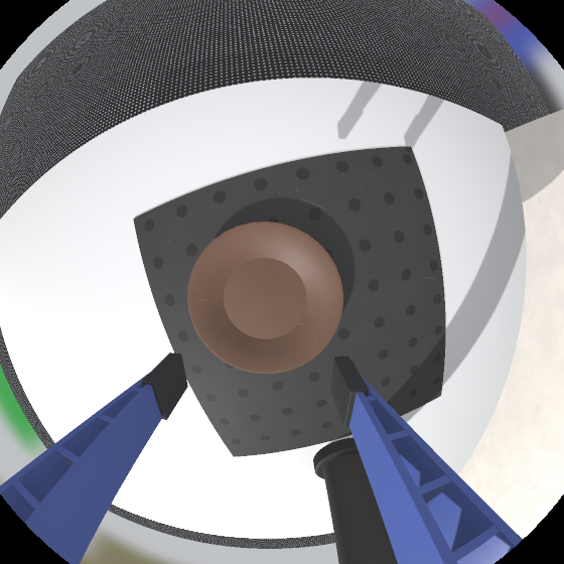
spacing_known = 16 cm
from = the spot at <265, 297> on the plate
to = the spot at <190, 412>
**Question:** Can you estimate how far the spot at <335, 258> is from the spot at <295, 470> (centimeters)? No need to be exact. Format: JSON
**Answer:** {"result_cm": 28}

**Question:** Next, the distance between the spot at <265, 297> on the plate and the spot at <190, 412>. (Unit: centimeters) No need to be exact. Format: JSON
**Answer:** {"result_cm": 16}

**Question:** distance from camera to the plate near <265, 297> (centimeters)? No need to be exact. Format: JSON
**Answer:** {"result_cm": 18}

